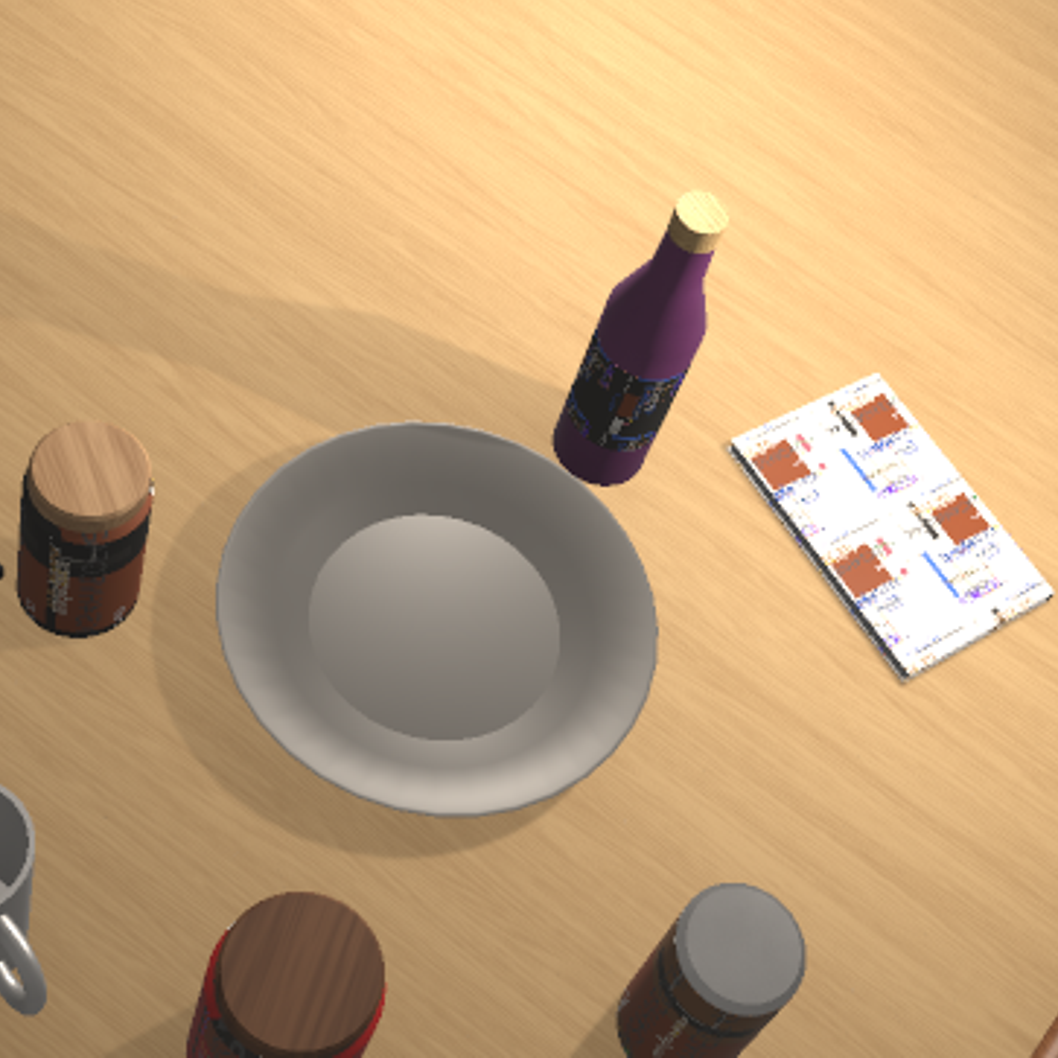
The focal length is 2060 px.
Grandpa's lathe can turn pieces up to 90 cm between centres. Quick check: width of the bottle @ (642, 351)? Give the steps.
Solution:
Distance ≈ 118.1 cm
Edges: (602, 316), (692, 358)
Apparent size = √((692 - 602)² + (358 - 316)²) = 99 px
Actual size = distance · apparent size / focal length = 118.1 · 99 / 2060 = 5.7 cm
